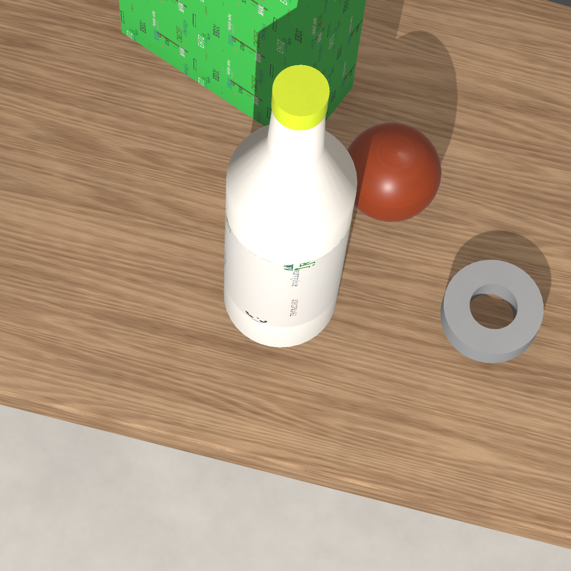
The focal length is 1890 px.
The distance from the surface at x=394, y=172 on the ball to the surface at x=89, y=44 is 25 centimeters.
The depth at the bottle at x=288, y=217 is 106 centimeters.
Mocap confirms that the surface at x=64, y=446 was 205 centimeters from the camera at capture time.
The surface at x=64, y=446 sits 205 centimeters from the camera.
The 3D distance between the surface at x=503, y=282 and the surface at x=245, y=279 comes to 21 centimeters.
